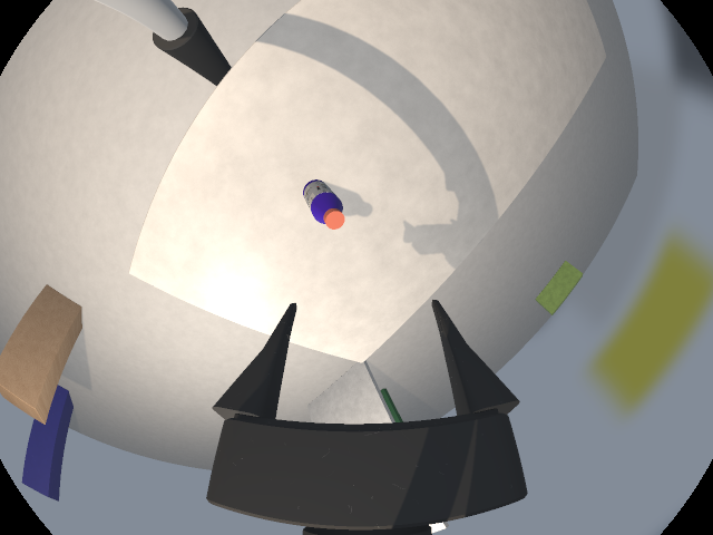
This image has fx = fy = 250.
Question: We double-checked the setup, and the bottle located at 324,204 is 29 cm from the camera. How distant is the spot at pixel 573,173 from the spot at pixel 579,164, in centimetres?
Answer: 12.8 cm

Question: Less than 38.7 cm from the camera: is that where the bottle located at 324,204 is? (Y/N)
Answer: Y

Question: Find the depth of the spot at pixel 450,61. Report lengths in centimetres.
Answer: 30.9 cm

